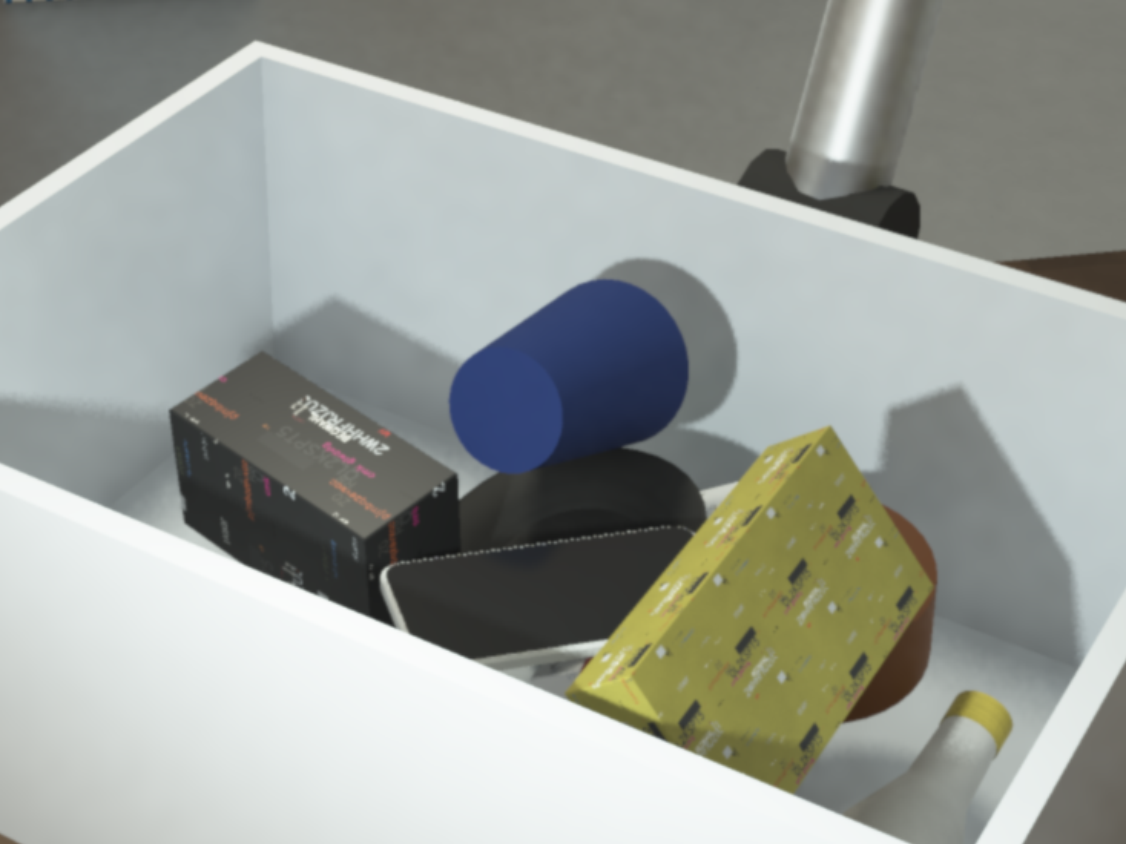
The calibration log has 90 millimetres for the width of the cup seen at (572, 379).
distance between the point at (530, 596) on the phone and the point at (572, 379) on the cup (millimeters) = 132
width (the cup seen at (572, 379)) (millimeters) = 90
